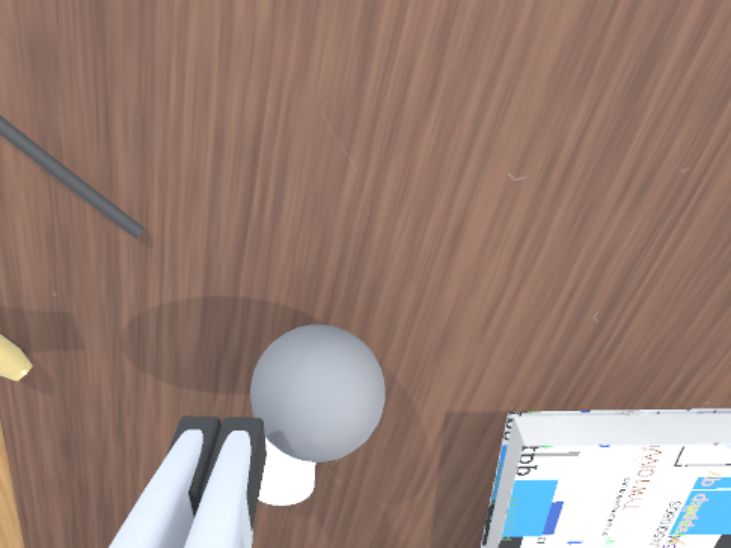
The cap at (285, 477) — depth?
I'd estimate 19 cm.
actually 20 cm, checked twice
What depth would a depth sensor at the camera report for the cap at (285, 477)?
That's 20 cm.
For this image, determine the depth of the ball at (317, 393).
The camera is 15 cm from the ball at (317, 393).
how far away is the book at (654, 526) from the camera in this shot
The camera is 22 cm from the book at (654, 526).
